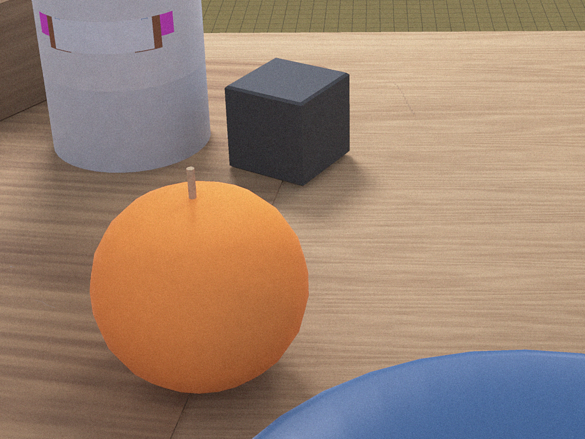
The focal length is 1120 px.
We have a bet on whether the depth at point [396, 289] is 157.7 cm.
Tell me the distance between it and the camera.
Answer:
42.1 cm
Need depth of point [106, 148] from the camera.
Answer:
50.5 cm
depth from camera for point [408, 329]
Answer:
39.8 cm
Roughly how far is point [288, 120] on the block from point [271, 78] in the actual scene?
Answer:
2.8 cm
